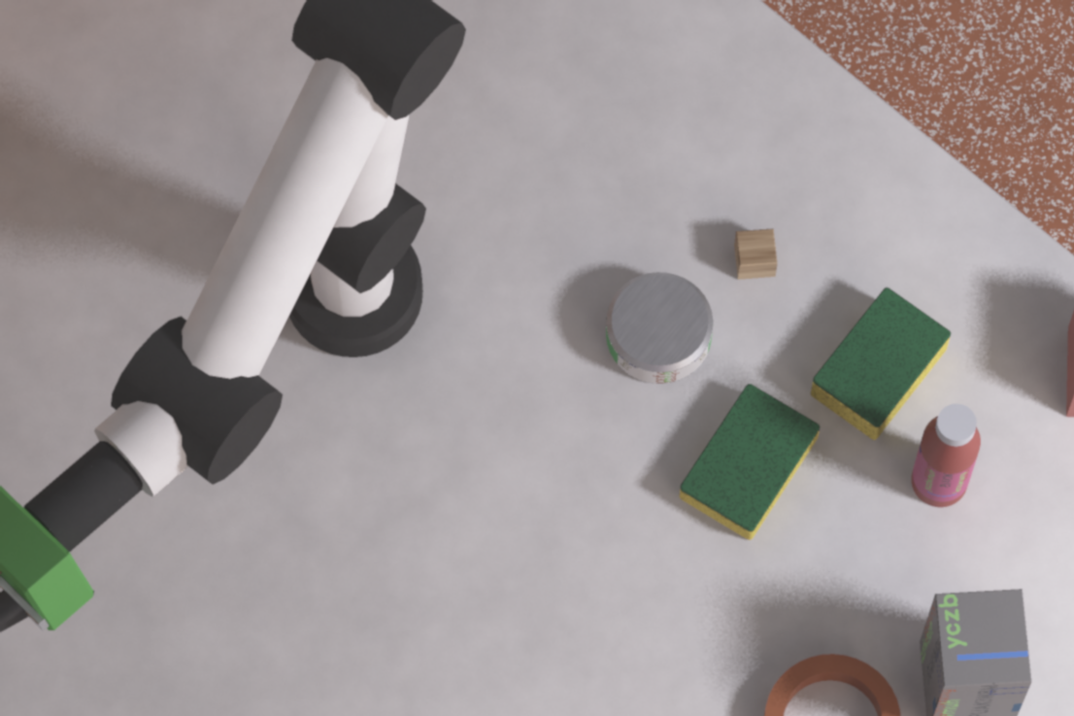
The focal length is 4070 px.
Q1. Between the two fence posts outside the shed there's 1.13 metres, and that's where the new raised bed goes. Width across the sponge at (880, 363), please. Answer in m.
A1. 0.07 metres.

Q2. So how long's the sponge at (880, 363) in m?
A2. 0.11 metres.

